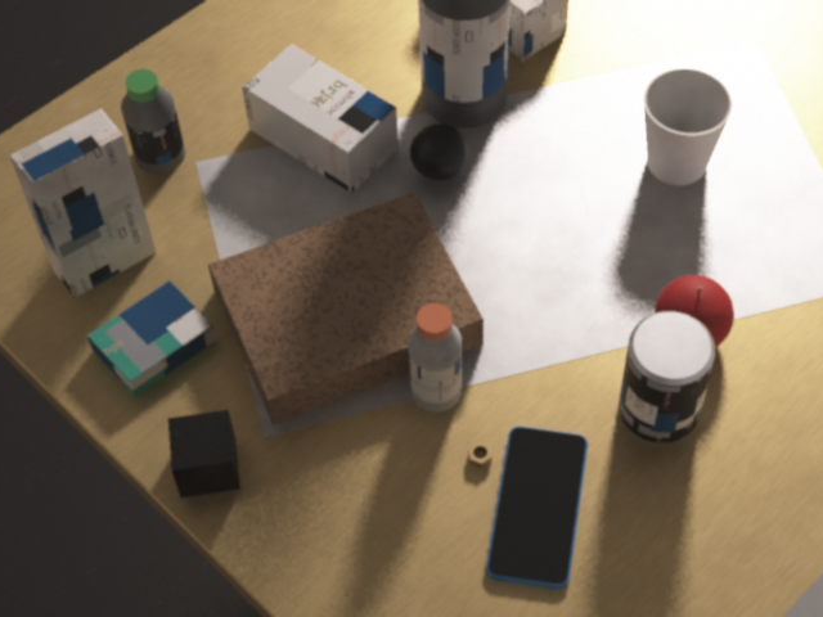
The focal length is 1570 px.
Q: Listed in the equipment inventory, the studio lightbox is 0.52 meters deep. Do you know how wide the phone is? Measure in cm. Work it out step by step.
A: Distance ≈ 135.2 cm
Edge pixels: (496, 501), (578, 513)
Size in pixels = √((578 − 496)² + (513 − 501)²) = 83 px
Real size = distance × size in pixels ÷ focal length = 135.2 × 83 ÷ 1570 = 7.1 cm
